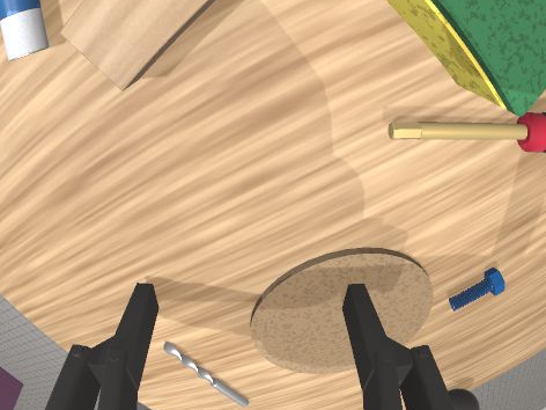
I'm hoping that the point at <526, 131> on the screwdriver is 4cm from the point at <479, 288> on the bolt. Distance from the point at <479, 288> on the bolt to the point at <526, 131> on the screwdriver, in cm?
~8.5cm.
